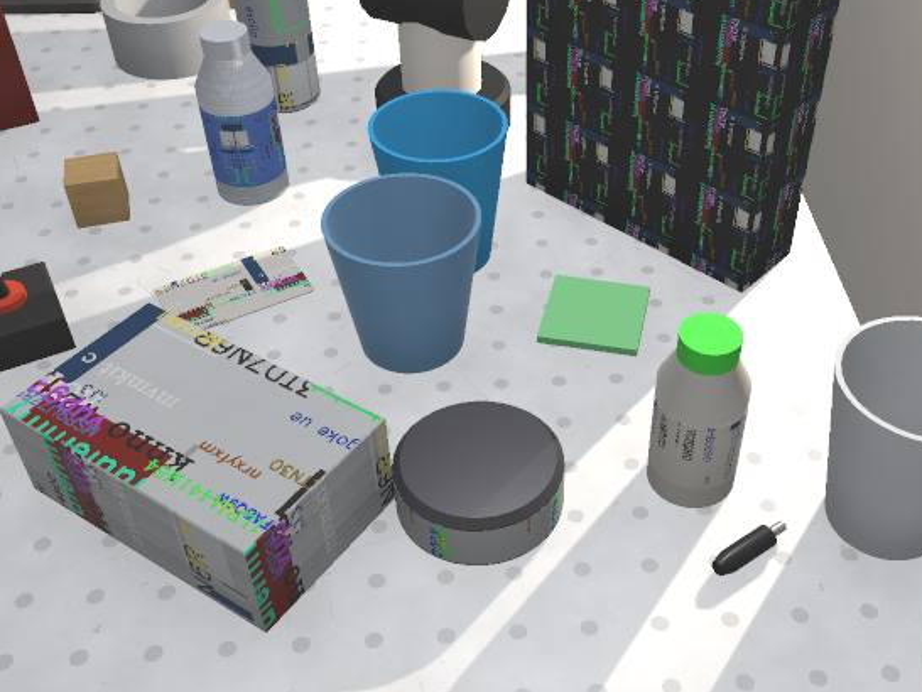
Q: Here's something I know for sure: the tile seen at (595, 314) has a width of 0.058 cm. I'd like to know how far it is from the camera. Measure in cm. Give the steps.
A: 0.058 cm can't be right, so I'll go by the picture.
Actual span: about 5.8 cm
Endpoints: (546, 308), (641, 321)
Span in pixels = sqrt((641 - 546)^2 + (321 - 308)^2) = 96 px
Focal length: about 1100 px
Distance = focal length * actual span / span in pixels = 1100 * 5.8 / 96 = 66.5 cm
